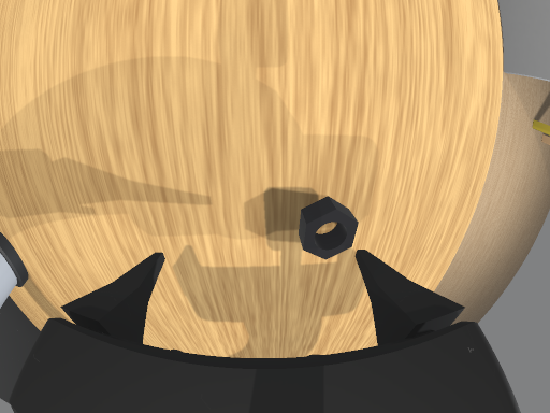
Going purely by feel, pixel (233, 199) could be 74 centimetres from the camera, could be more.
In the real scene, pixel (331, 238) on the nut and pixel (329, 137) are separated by 6.4 centimetres, point to point.
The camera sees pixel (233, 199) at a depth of 12.8 centimetres.
